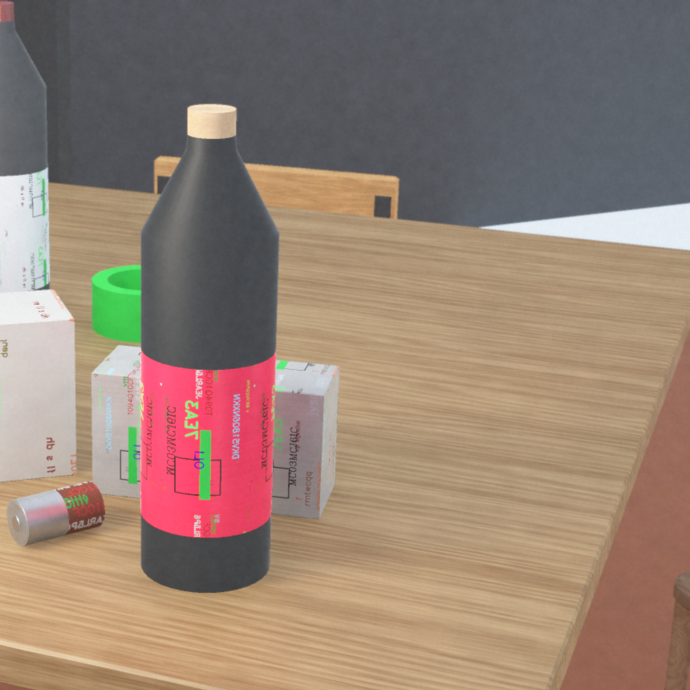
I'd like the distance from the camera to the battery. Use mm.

1106 millimeters

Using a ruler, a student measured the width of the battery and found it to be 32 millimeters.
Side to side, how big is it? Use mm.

32 millimeters

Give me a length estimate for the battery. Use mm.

68 millimeters

